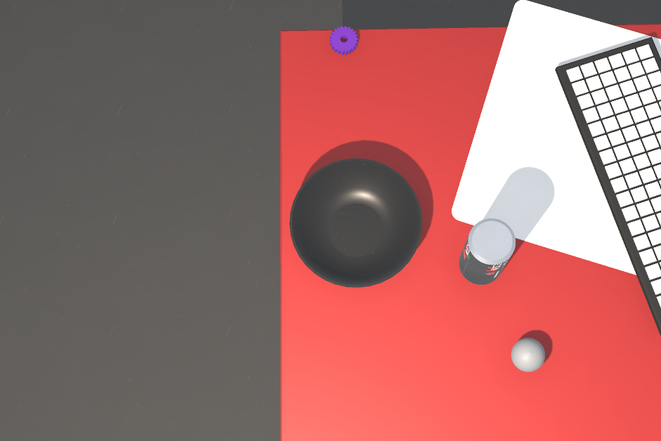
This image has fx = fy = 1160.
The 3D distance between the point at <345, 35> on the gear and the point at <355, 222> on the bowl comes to 0.24 m.
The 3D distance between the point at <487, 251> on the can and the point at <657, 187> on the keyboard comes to 0.27 m.
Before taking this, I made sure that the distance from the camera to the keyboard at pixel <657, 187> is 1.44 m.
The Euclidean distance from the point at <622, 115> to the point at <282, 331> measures 0.51 m.
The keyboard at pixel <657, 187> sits 1.44 m from the camera.
